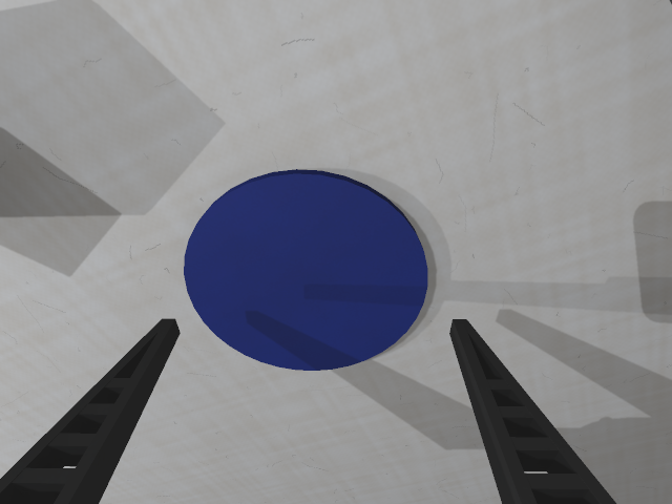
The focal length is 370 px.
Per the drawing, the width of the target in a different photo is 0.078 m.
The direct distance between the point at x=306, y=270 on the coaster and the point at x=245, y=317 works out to 0.034 m.
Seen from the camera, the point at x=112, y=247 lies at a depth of 0.133 m.
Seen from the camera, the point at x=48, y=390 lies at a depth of 0.176 m.
